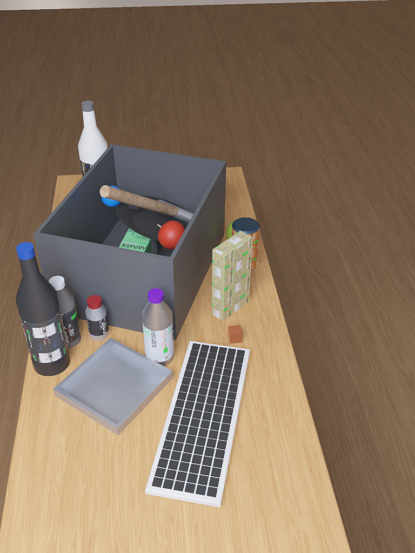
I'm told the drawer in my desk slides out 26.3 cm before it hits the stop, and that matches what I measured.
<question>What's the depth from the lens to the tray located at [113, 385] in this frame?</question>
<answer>123 cm</answer>
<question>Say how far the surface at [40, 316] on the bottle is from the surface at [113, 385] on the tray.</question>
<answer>20.6 cm</answer>
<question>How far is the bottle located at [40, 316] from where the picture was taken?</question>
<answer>114.6 cm</answer>
